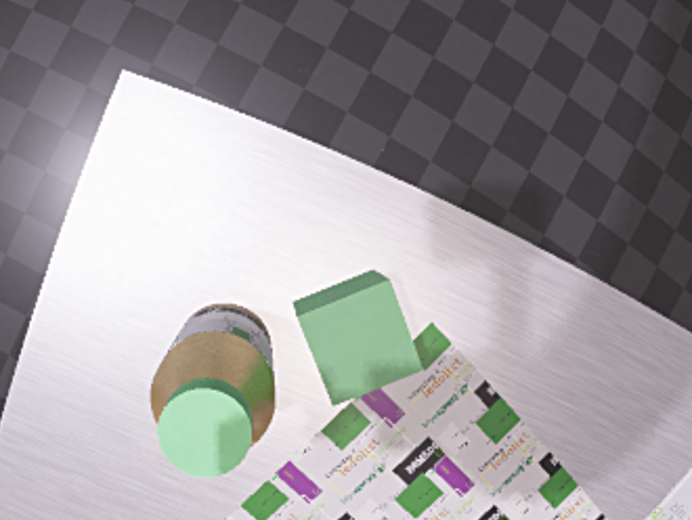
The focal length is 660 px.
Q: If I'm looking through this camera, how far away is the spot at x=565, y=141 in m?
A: 0.332 meters
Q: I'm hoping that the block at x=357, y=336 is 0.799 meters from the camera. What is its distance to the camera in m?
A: 0.281 meters
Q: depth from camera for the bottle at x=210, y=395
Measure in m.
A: 0.198 meters
